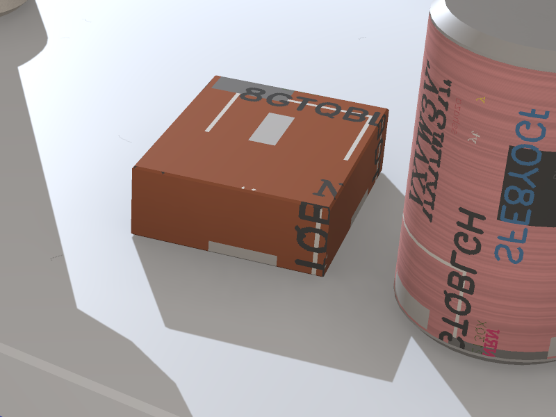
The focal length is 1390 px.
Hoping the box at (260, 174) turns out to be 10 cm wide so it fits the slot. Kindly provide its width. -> 8.7 cm
